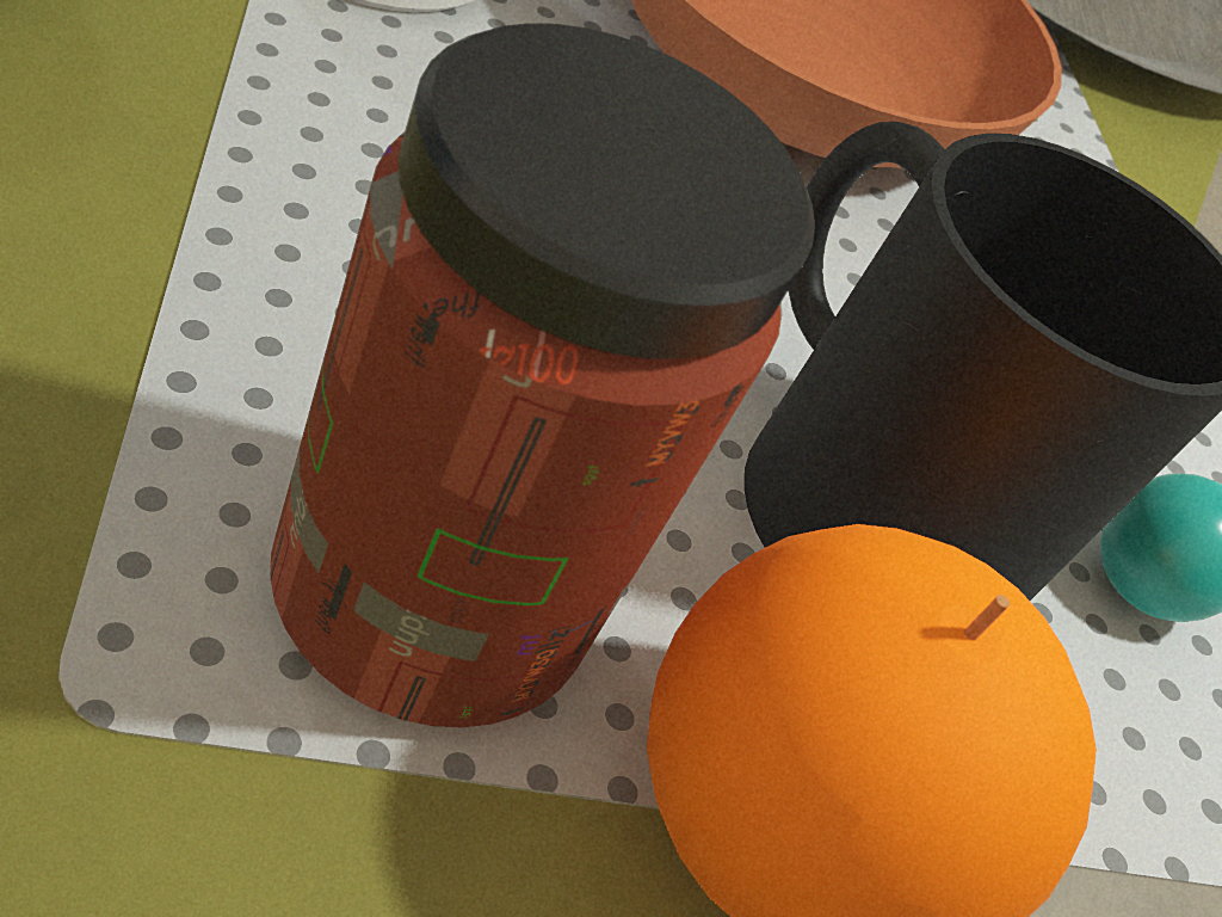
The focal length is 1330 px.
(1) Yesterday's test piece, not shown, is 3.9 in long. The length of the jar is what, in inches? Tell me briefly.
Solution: The longest visible dimension of the jar is 5.2 in.
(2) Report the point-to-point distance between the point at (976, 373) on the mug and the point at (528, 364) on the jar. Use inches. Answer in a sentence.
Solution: The Euclidean distance from the point at (976, 373) on the mug to the point at (528, 364) on the jar measures 4.6 in.
